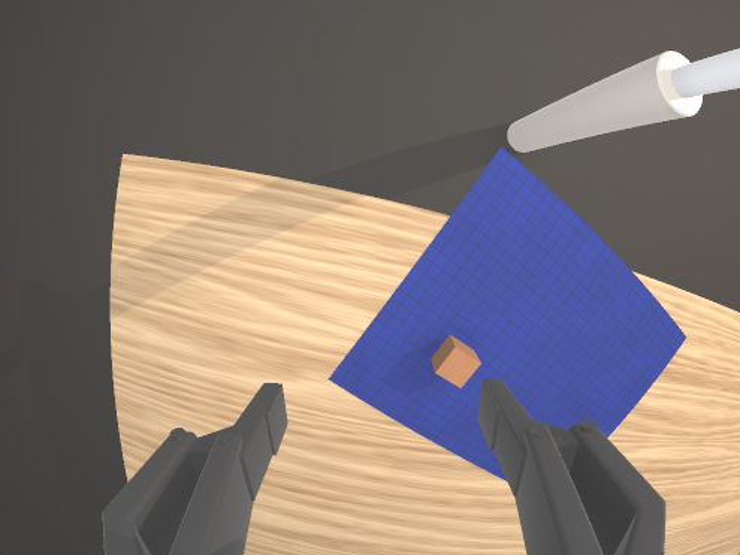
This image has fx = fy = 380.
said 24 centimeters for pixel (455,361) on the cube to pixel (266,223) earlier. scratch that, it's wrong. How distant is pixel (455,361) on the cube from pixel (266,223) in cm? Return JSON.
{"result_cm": 25.4}
